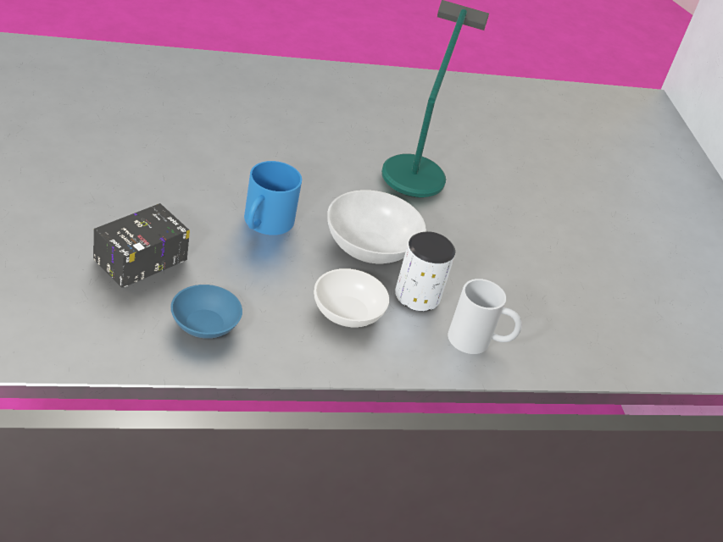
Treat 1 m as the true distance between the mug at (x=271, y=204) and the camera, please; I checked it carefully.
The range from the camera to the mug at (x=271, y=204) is 1 m.
